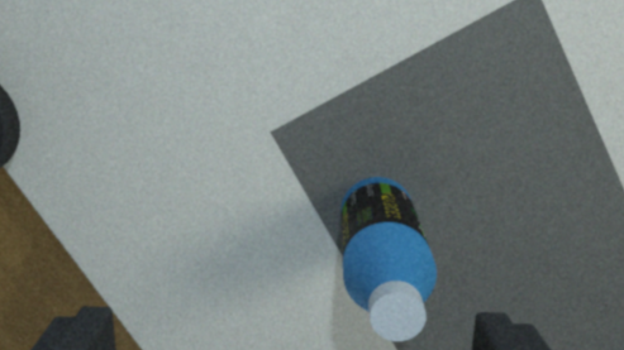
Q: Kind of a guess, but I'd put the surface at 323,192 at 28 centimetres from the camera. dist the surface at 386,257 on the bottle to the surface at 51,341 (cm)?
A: 25
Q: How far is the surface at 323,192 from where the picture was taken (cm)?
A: 46
